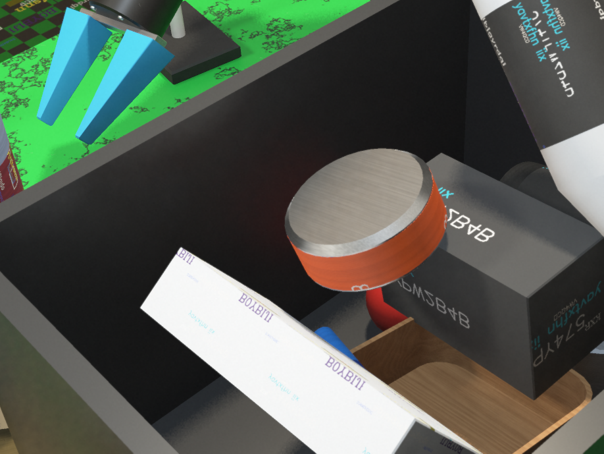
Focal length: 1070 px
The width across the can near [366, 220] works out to 0.08 meters.
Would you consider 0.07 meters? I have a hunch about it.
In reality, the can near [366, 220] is 0.08 meters wide.
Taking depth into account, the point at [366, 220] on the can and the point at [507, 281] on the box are 0.08 meters apart.
